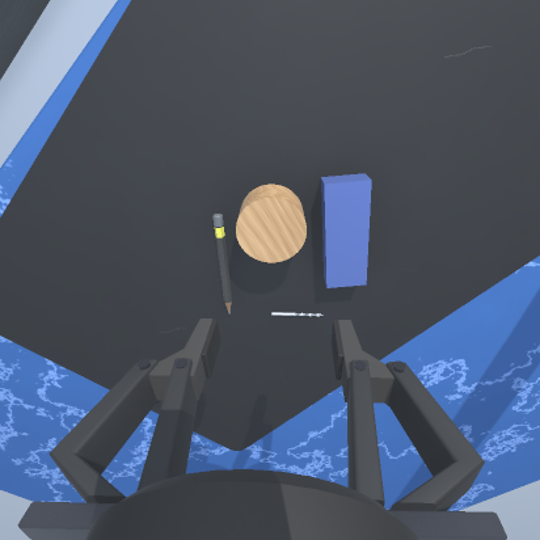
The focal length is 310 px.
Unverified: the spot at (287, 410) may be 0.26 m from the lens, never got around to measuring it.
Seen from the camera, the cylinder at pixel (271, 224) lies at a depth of 0.22 m.
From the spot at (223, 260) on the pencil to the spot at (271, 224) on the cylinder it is 0.06 m.
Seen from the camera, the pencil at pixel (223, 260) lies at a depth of 0.27 m.
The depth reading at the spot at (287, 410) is 0.38 m.
